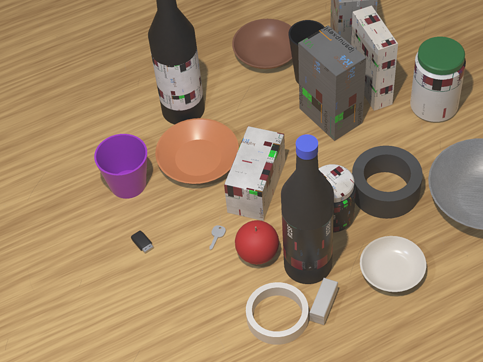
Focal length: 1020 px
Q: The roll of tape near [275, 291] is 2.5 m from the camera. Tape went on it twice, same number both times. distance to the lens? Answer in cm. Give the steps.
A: Depth = 250.0 cm, as given
So the depth is 250.0 cm.
